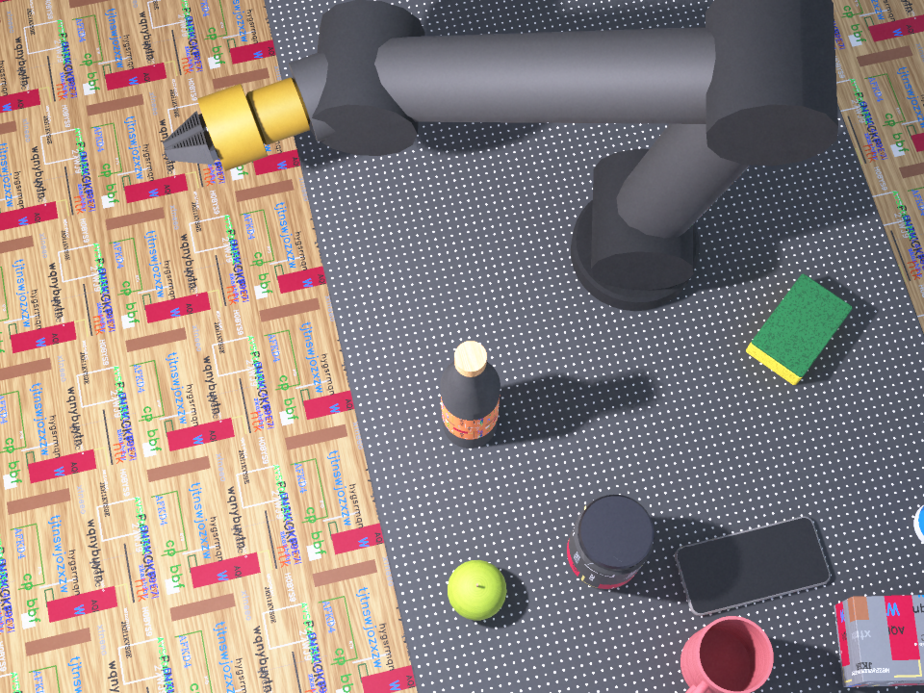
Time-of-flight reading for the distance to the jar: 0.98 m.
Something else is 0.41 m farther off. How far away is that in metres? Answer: 1.39
